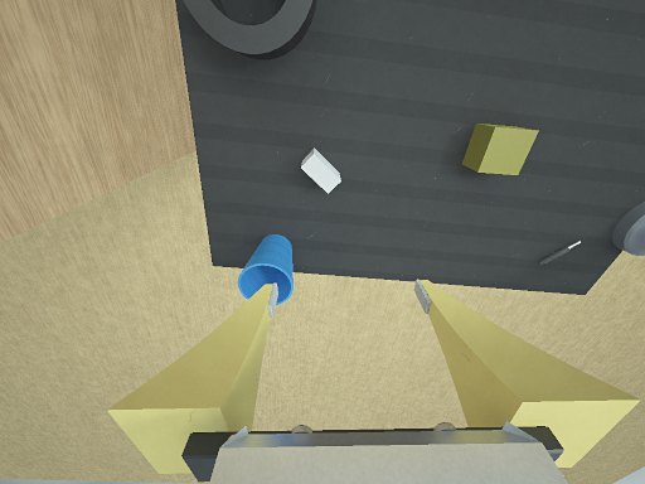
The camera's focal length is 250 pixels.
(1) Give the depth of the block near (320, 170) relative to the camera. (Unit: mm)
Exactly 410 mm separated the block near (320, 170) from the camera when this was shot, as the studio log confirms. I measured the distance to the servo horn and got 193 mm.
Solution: 410 mm.
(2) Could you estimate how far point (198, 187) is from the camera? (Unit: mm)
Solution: 1793 mm.
